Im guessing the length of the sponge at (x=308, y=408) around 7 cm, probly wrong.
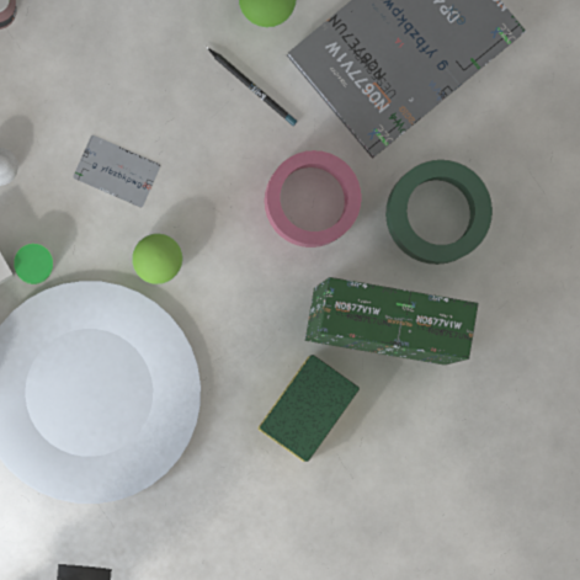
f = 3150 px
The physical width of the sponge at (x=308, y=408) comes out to 7 cm.
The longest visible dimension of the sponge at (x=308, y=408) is 10 cm.
